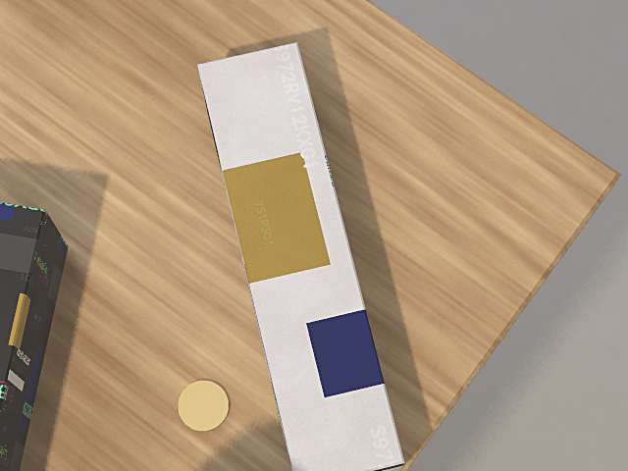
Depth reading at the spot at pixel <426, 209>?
around 653 millimeters
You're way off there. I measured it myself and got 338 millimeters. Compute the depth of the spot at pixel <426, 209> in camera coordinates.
338 millimeters
